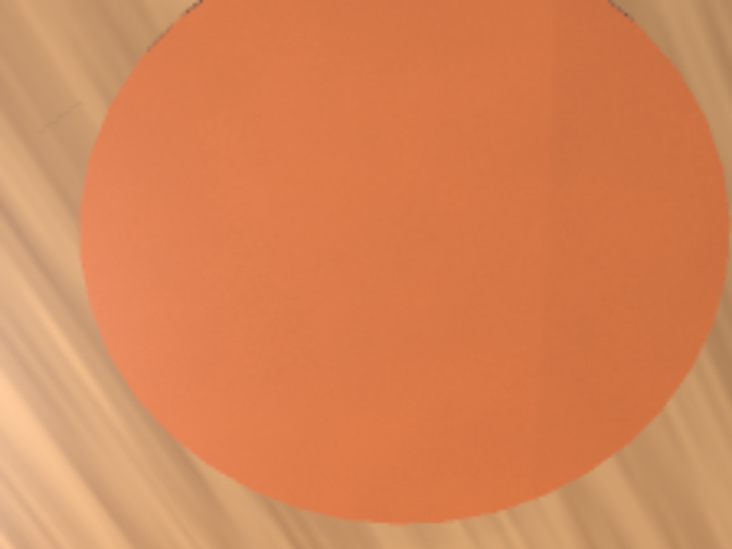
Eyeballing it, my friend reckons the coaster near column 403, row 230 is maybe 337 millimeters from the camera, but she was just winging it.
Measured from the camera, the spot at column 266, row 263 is 170 millimeters away.
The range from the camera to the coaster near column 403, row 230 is 167 millimeters.
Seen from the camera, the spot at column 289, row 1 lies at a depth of 151 millimeters.
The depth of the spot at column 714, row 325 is 178 millimeters.
